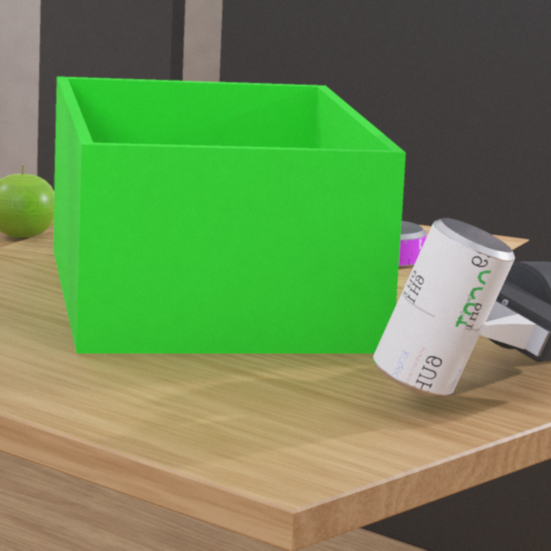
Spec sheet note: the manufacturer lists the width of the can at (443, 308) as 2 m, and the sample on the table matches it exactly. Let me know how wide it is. It looks closer to 0.06 m, so I'd double-check that 2 m.
